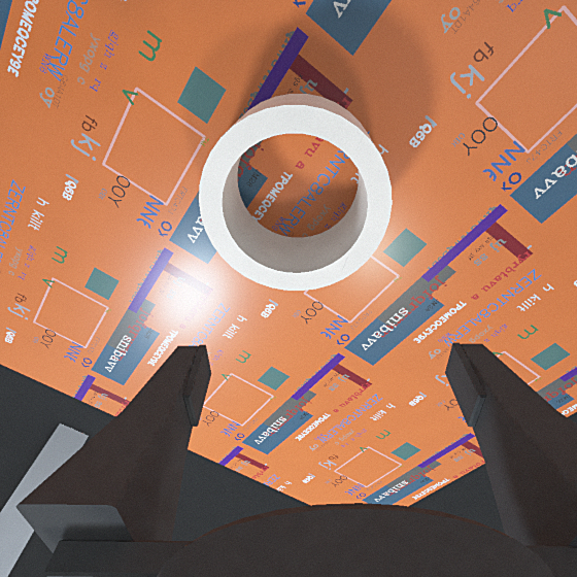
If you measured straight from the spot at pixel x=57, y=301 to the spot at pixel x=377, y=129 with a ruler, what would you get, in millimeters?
About 267 millimetres

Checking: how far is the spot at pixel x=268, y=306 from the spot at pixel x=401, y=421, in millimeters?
About 174 millimetres

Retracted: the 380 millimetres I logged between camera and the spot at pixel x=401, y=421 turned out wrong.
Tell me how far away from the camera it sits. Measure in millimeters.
About 356 millimetres

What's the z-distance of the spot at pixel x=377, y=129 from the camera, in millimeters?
About 223 millimetres

